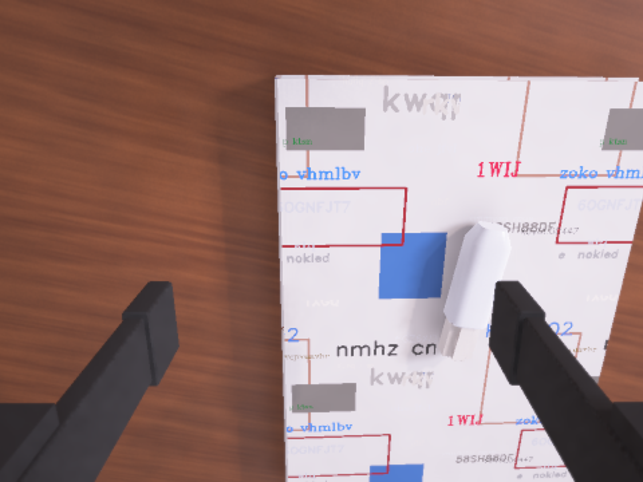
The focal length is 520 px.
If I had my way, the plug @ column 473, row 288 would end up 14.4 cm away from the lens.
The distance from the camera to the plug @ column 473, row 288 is 18.2 cm.
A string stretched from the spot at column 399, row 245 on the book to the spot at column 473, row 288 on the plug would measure 3 cm.
